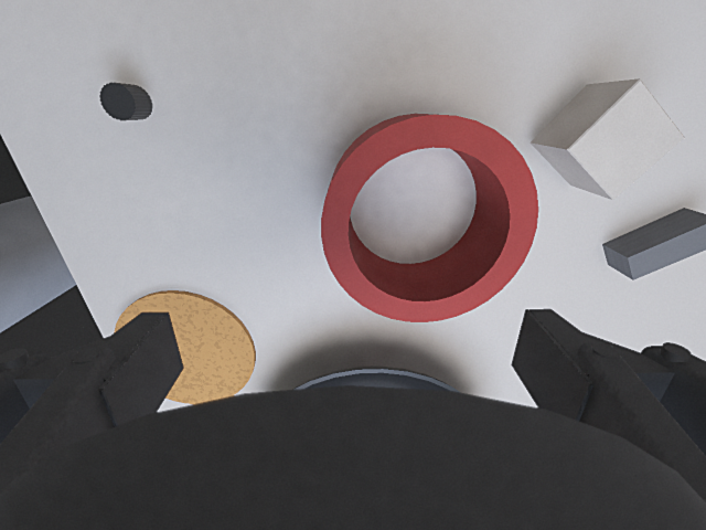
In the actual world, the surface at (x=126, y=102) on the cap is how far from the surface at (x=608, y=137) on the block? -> 22.8 cm
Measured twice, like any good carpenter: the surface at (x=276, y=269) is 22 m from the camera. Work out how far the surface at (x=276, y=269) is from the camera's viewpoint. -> Roughly 22.2 cm. The 22 m figure must have the wrong number or unit.
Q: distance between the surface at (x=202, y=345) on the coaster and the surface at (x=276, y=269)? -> 8.1 cm
